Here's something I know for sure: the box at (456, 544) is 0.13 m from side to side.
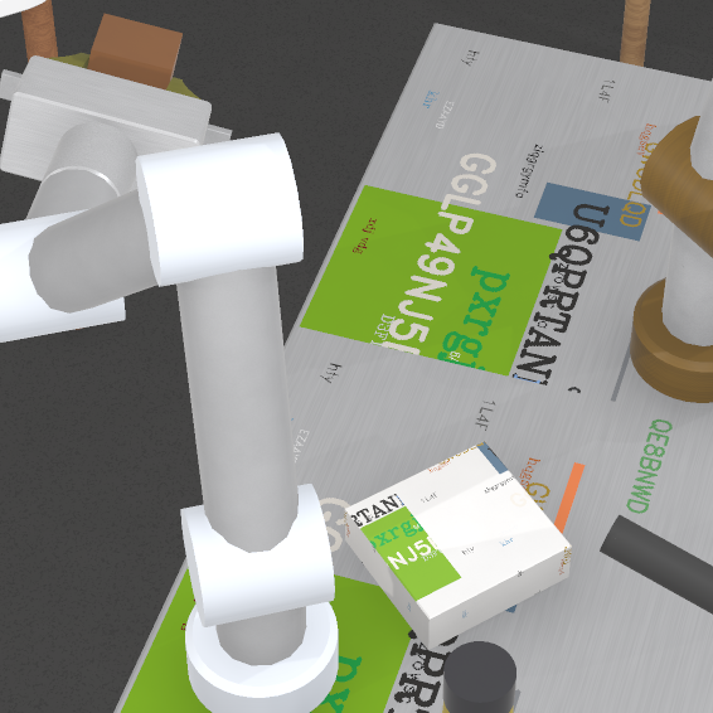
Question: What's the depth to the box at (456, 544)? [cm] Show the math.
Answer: Real span ≈ 13.0 cm, as given
Edges: (378, 583), (534, 501)
Apparent span = √((534 − 378)² + (583 − 501)²) = 176 px
Focal length ≈ 2390 px
Depth = focal length × real span ÷ apparent span = 2390 × 13.0 ÷ 176 = 176.5 cm
